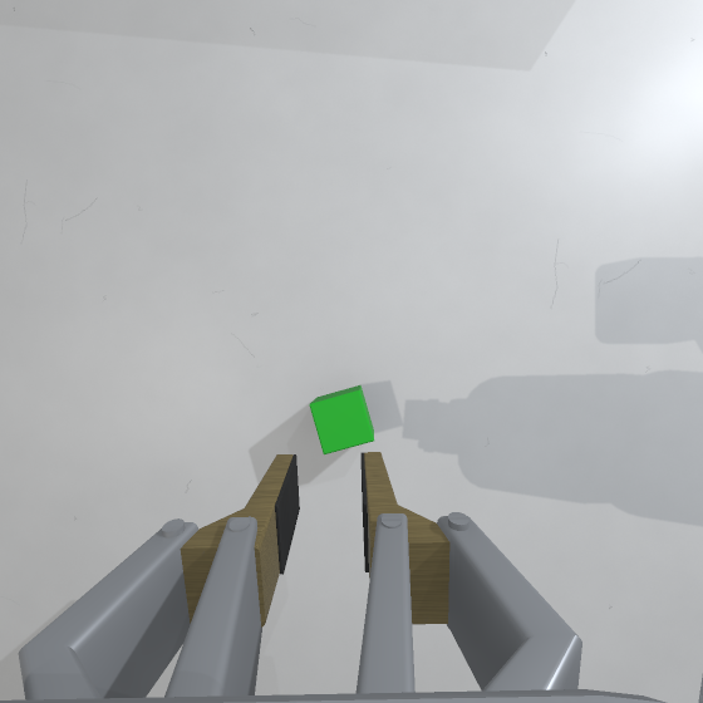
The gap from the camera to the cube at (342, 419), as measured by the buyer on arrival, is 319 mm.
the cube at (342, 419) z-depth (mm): 319
